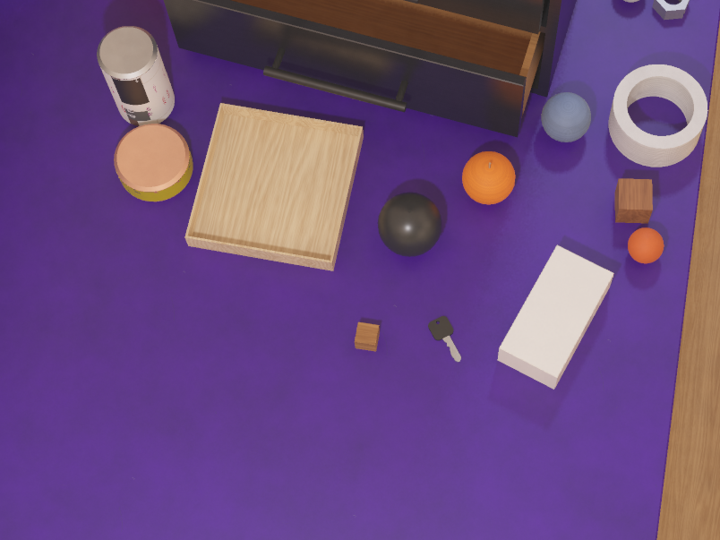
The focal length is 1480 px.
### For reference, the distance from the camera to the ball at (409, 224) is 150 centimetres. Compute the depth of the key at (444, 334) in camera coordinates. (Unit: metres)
~1.52m

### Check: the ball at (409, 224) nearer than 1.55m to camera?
yes

